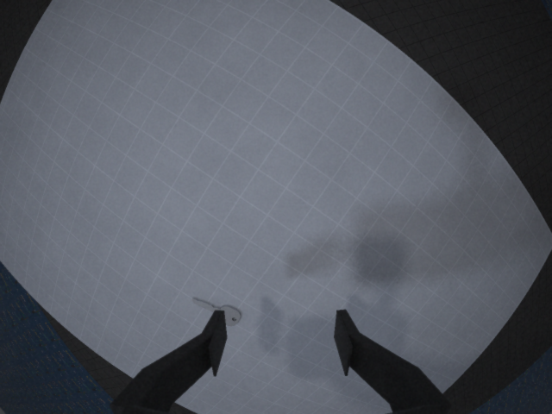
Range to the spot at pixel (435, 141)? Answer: The spot at pixel (435, 141) sits about 196 mm away.
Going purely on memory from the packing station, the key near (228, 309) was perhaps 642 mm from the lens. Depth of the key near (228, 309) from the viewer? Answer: Maybe 218 mm.
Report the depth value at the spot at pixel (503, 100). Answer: The spot at pixel (503, 100) sits about 187 mm away.
